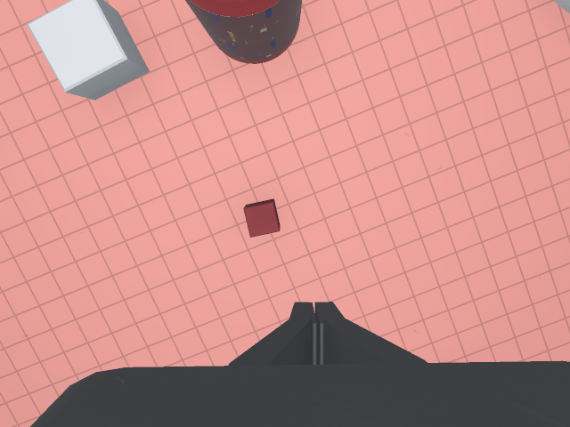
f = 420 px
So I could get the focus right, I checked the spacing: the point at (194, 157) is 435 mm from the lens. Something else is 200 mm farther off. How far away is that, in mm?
That would be 635 mm.
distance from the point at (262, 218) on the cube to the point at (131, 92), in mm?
184 mm
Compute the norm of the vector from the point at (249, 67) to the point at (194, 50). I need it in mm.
Straight line: 57 mm.
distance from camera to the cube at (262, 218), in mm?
The depth is 413 mm.
